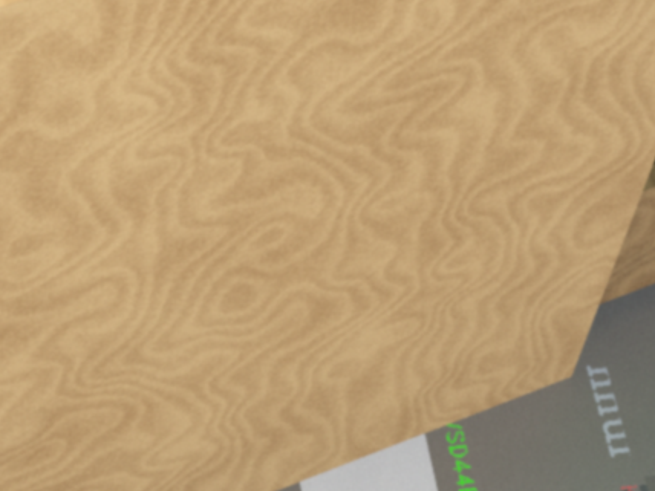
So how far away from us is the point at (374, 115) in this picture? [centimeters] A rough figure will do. 62 cm
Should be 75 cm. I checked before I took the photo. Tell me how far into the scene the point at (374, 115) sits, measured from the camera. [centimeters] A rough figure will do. 75 cm
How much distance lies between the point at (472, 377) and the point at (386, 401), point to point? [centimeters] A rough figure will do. 4 cm
